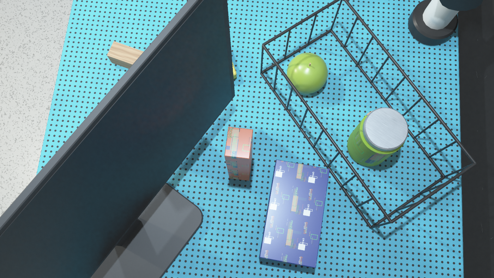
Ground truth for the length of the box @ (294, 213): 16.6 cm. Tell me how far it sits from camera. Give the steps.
Actual size: about 16.6 cm (as stated)
Opposite edges: (287, 263), (304, 164)
Size in the image = sqrt((304 - 287)^2 + (263 - 164)^2) = 100 px
Focal length: about 470 px
Depth = focal length * actual size / size in the image = 470 * 16.6 / 100 = 78.0 cm
